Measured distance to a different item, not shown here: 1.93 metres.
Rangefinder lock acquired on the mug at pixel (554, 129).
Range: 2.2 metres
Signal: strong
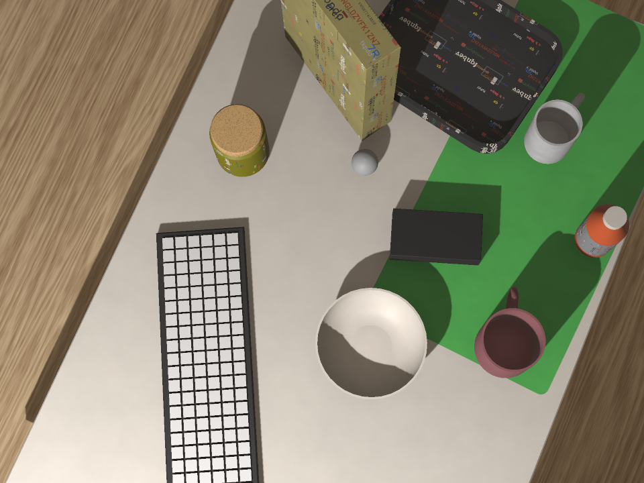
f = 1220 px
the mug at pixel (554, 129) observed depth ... 2.2 metres
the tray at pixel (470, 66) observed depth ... 2.23 metres
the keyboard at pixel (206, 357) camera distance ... 2.12 metres
